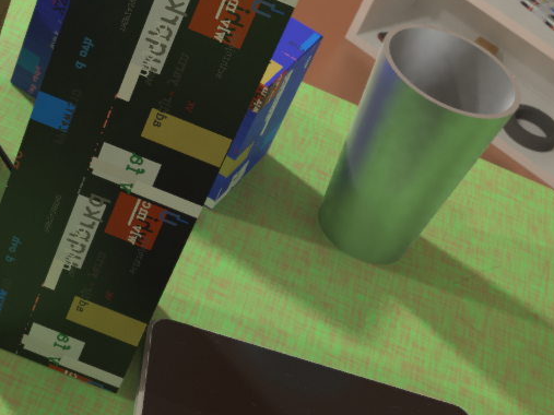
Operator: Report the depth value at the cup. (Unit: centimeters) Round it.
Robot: 68 centimeters
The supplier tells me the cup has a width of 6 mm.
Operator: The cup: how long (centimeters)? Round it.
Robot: 12 centimeters
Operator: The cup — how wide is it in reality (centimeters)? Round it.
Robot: I think there's been a mix-up: it looks like 6 centimeters, not 6 mm.
